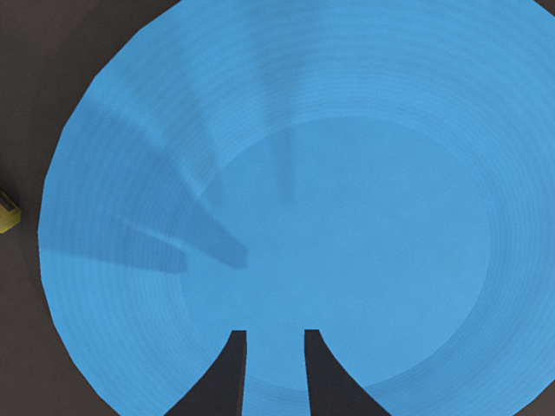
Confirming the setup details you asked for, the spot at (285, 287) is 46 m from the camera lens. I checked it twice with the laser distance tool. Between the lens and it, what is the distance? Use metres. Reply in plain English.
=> 46 m can't be right. It looks like about 0.166 m.
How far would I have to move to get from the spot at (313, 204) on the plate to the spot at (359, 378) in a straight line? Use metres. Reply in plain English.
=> My estimate is 0.098 m.
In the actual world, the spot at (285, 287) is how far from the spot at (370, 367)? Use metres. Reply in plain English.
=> I'd say 0.065 m.
